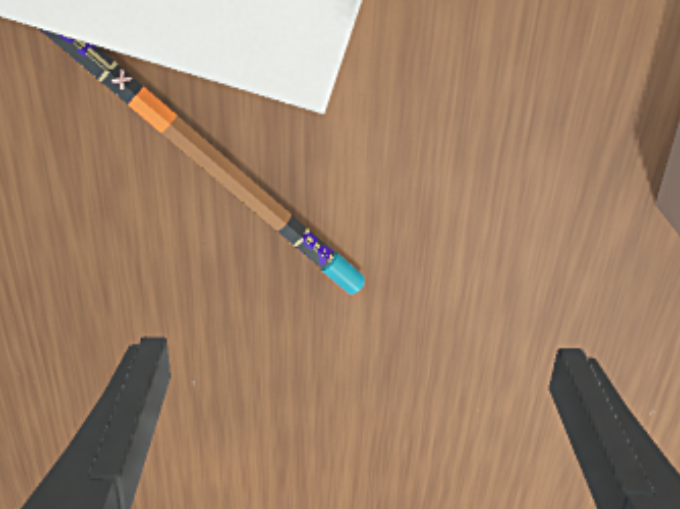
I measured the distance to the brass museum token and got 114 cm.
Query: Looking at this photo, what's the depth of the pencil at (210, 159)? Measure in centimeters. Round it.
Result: 19 cm
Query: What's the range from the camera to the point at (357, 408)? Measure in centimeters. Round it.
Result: 26 cm
